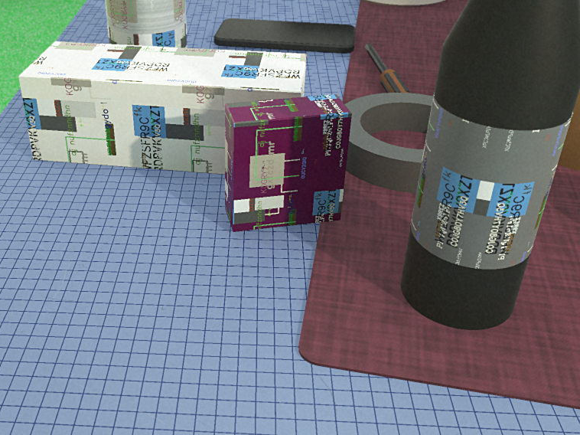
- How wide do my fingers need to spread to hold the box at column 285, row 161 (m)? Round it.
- Approximately 0.07 metres
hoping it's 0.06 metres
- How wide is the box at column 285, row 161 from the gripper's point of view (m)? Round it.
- Approximately 0.07 metres
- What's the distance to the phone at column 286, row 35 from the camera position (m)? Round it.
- Approximately 0.7 metres
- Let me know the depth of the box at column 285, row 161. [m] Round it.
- Approximately 0.4 metres
